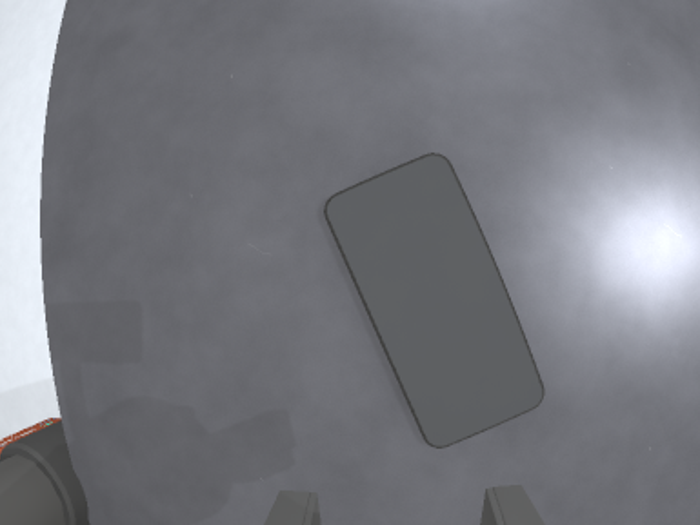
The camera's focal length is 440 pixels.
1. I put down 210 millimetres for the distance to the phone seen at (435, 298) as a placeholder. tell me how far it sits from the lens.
221 millimetres
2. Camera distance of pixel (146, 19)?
258 millimetres
